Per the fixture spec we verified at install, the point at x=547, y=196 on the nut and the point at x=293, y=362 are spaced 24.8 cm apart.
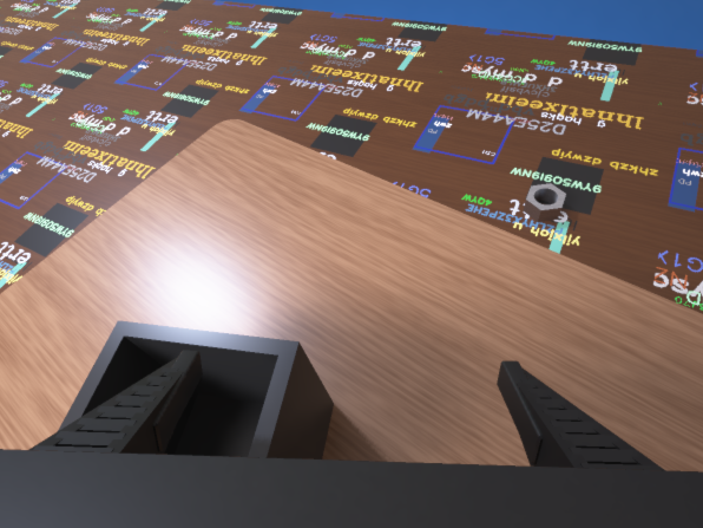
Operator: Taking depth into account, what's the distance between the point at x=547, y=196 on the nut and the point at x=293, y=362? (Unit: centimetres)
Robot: 24.8 cm.
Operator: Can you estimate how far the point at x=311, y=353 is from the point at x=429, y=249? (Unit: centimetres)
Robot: 11.8 cm.
